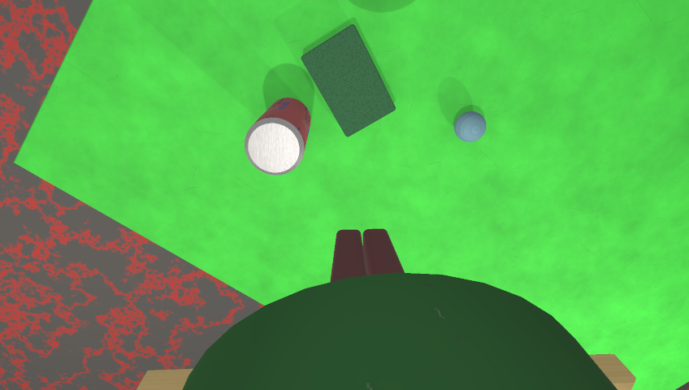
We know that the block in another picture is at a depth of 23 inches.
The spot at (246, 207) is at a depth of 18.4 inches.
